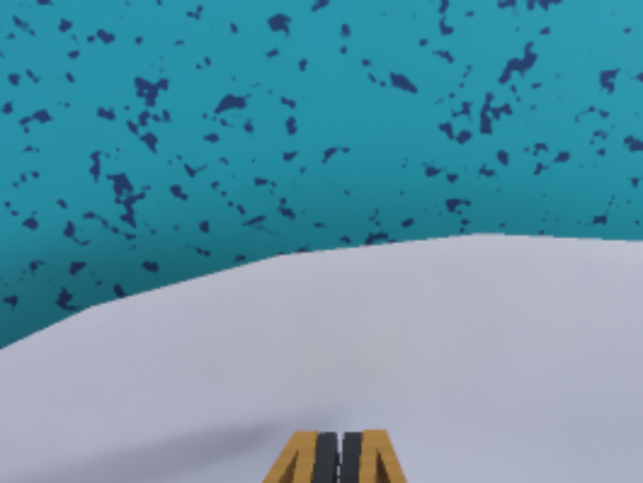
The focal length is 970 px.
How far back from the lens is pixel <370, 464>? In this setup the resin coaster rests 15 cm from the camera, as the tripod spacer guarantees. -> 10.6 cm.
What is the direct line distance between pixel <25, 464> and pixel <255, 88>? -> 5.2 cm.
